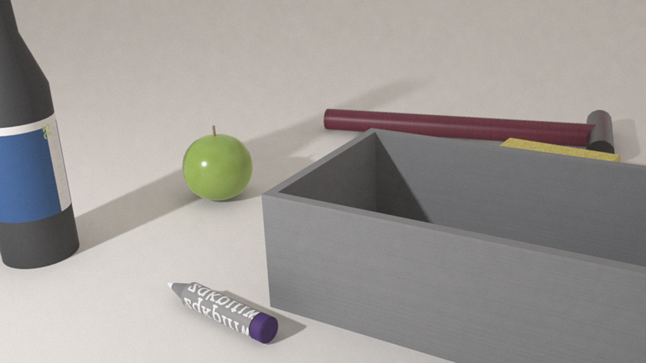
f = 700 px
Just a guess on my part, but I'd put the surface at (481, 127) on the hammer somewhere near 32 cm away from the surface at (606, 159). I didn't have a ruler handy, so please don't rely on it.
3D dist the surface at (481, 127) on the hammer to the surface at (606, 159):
16 cm
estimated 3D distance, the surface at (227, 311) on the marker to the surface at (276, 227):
6 cm
